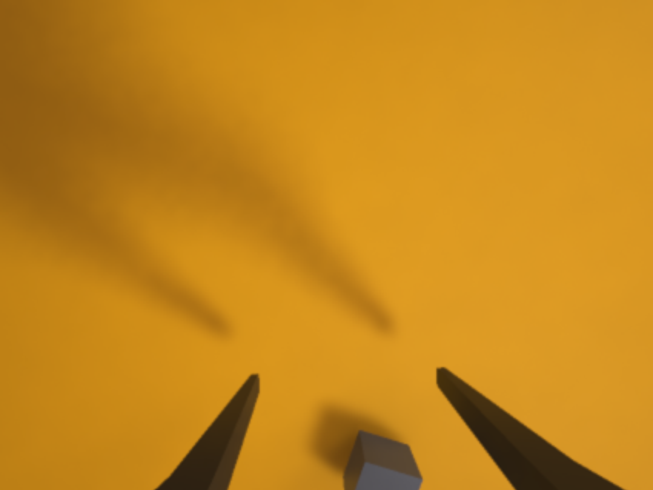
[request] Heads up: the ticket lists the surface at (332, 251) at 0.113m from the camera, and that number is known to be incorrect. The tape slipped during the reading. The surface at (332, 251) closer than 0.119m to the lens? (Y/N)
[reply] N
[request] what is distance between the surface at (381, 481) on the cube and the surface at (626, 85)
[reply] 0.169m
